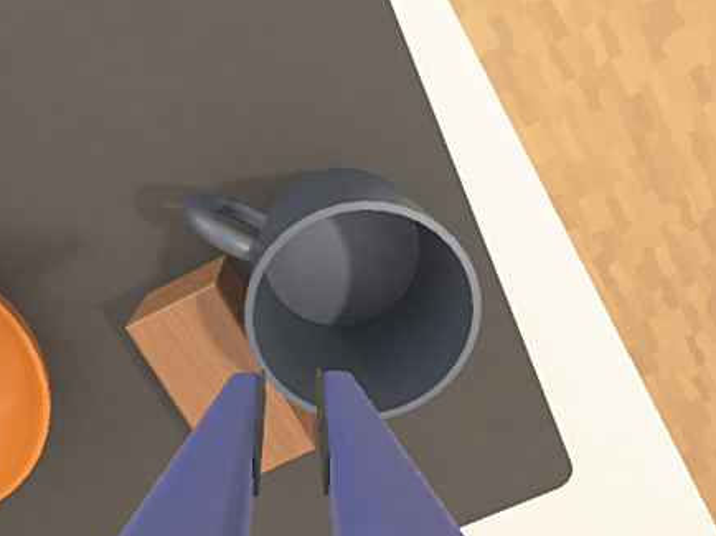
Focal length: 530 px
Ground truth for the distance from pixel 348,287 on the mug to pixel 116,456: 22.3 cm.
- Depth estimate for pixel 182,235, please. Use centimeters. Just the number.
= 35.1
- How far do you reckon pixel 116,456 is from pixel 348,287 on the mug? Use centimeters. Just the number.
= 22.3
